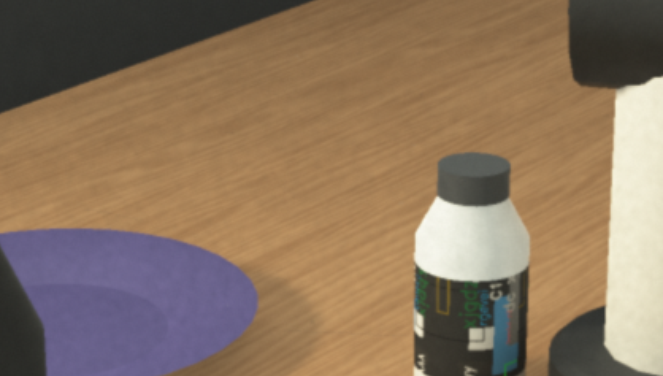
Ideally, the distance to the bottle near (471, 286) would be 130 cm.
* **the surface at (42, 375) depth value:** 55.7 cm
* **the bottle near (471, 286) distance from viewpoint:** 92.1 cm
